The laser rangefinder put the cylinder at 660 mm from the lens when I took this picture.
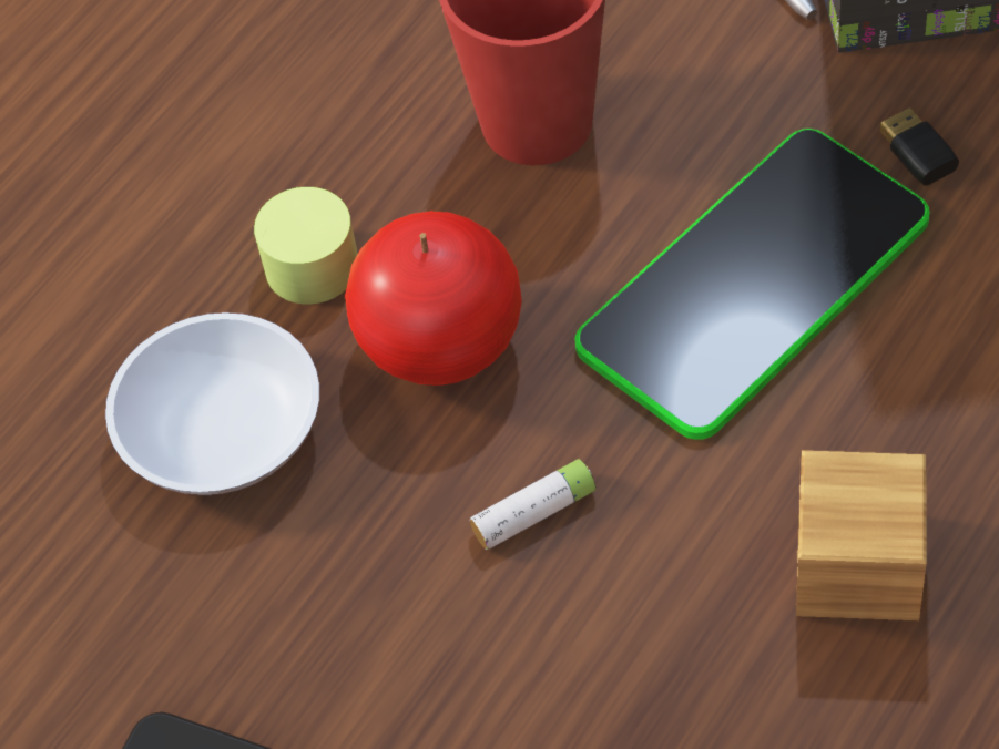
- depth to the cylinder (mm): 660
